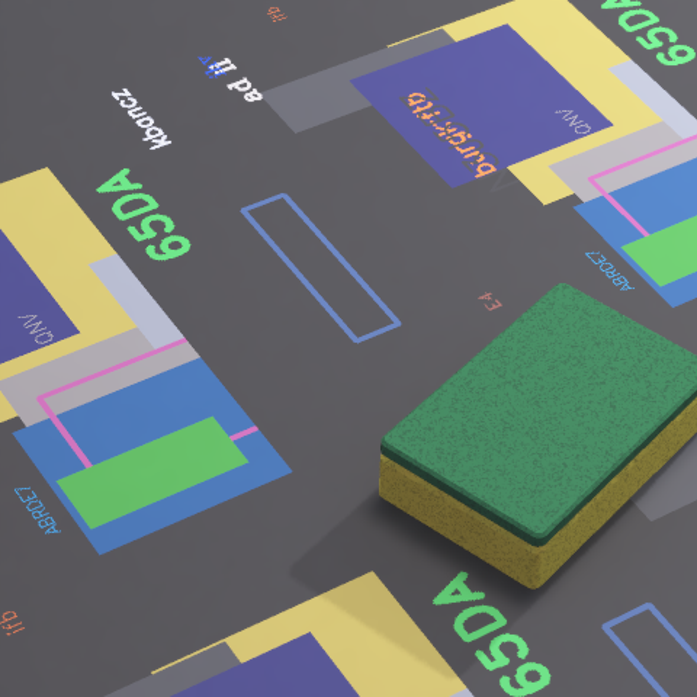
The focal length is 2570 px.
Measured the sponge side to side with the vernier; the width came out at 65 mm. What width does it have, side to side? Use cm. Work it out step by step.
Real size = 6.5 cm, as given
No estimate is needed, so the answer is 6.5 cm.
